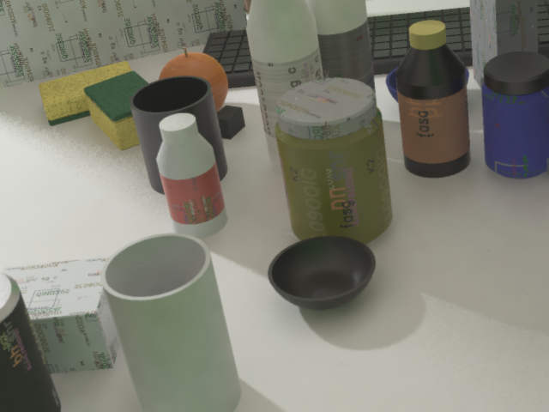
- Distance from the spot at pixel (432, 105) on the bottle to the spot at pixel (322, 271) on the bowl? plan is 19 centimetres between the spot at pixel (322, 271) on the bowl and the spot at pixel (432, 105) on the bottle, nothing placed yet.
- That's roughly 17.5 centimetres.
